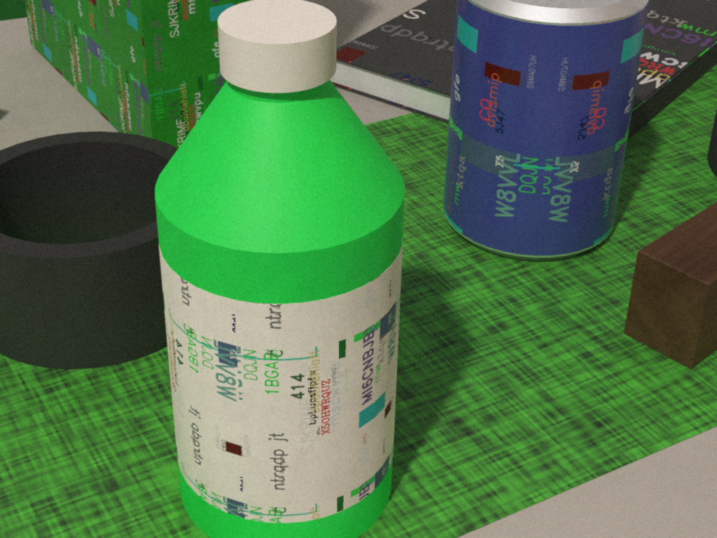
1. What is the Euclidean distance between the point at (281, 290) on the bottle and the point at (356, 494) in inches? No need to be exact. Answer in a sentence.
That's roughly 3 inches.
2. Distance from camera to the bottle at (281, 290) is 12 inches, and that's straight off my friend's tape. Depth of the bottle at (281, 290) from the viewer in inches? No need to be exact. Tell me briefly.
According to the information above, 12 inches.
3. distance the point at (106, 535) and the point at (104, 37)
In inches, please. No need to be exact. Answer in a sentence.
I get 11 inches.
